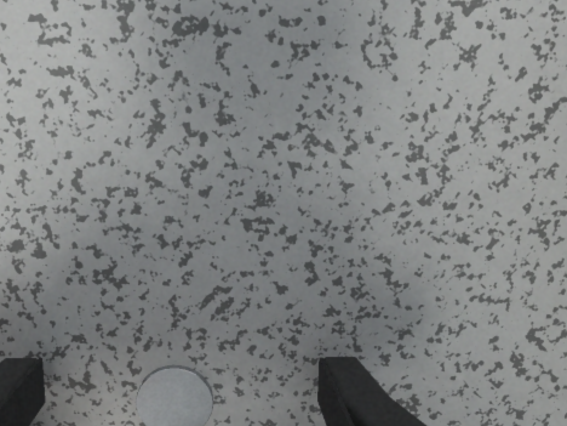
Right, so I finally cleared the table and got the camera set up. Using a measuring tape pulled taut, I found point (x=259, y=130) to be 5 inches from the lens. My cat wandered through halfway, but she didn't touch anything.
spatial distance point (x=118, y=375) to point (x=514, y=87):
6 inches.
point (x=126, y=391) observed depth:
5 inches.
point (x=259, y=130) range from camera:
5 inches.
